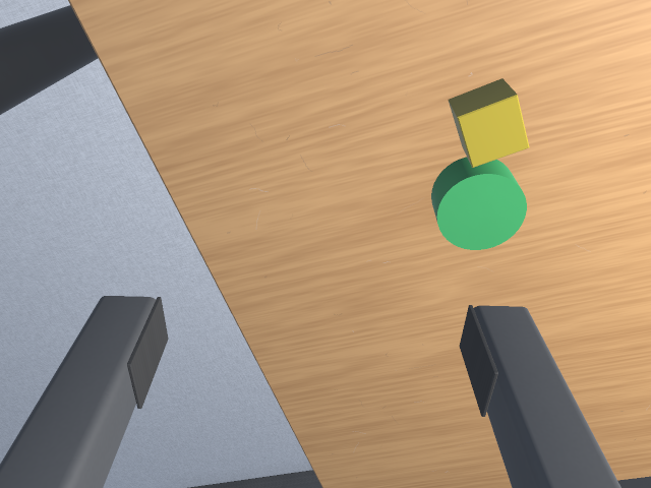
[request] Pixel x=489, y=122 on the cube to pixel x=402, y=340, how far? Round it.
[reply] Approx. 7 inches.
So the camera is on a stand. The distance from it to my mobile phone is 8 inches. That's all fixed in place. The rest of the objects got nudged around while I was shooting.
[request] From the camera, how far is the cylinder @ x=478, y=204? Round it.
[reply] Approx. 12 inches.
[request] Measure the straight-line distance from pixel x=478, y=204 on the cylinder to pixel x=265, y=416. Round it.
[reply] Approx. 61 inches.
